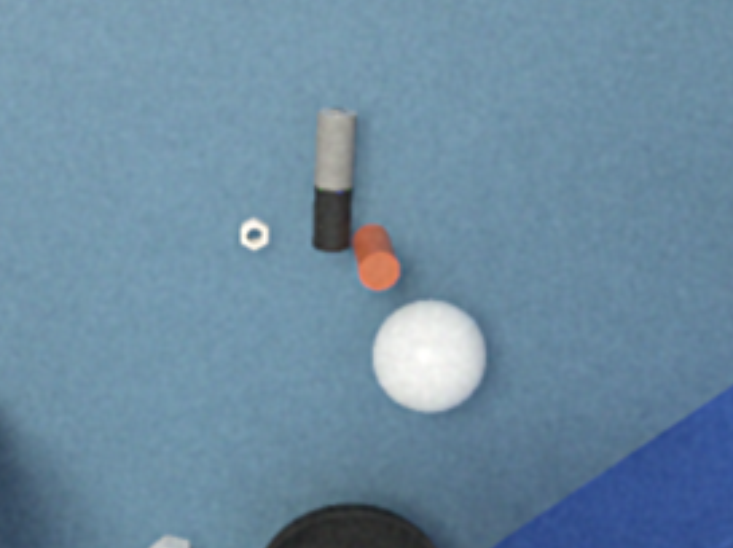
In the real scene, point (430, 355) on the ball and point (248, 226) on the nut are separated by 83 mm, point to point.
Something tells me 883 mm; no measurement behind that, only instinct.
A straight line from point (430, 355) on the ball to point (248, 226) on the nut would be 83 mm long.
